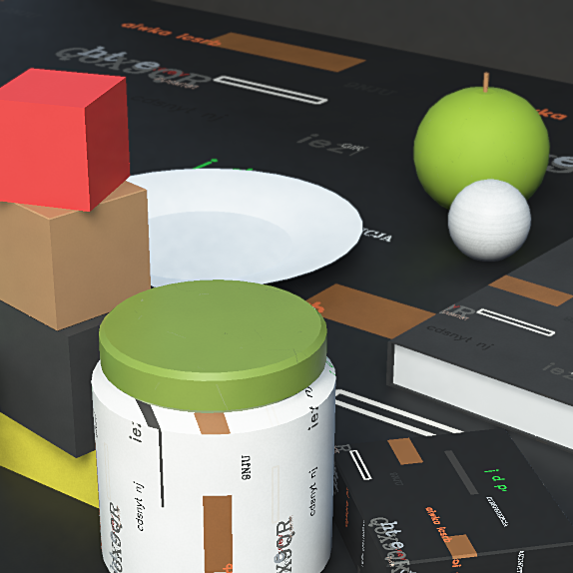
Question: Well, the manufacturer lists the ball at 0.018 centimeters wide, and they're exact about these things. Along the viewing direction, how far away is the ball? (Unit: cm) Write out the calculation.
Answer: 0.018 centimeters can't be right, so I'll go by the picture.
Real size ~ 4.2 cm
Edges: (448, 220), (530, 220)
Size in pixels = 530 - 448 = 82 px
Focal length ~ 1580 px
Depth = focal length * real size / size in pixels = 1580 * 4.2 / 82 = 80.9 cm
